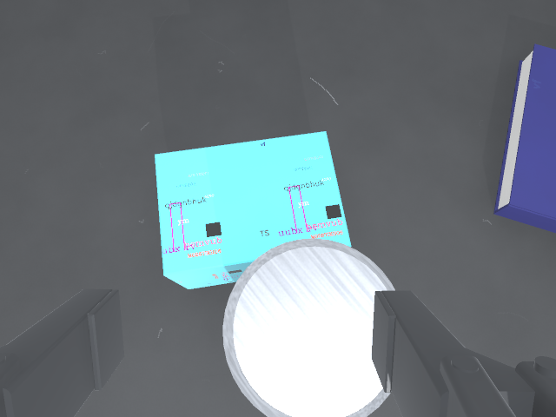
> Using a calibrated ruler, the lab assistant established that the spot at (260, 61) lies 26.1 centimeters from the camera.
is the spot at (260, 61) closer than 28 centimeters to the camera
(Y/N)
Y
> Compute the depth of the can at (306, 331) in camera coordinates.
11.4 centimeters
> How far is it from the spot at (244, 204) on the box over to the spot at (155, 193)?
8.2 centimeters
